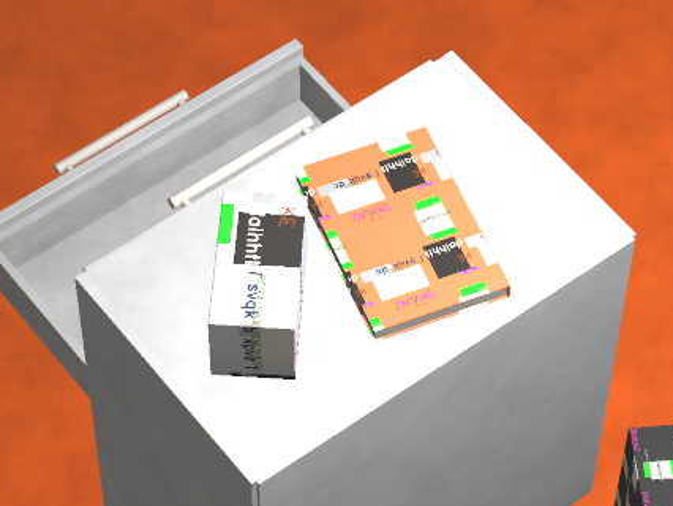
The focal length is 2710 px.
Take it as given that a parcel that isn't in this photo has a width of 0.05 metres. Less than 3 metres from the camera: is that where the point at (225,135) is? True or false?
True
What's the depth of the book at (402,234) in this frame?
Looks like 2.23 metres.
